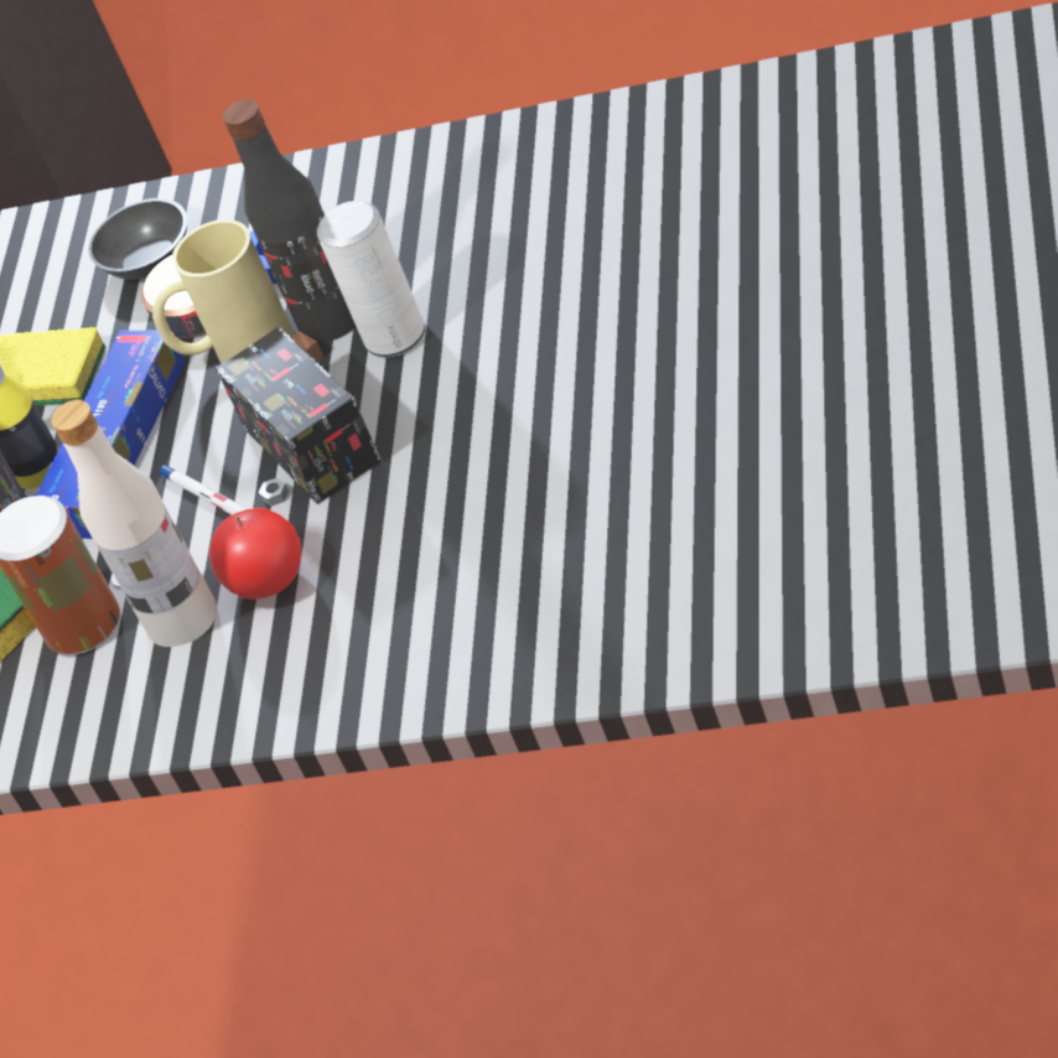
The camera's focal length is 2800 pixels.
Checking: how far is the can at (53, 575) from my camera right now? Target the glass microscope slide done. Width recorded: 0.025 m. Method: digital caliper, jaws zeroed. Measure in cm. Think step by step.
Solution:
Physical span: about 6.4 cm
Edge pixels: (18, 596), (90, 553)
Span in the image = sqrt((90 - 18)^2 + (596 - 553)^2) = 84 px
Depth = focal length * physical span / span in the image = 2800 * 6.4 / 84 = 213.3 cm
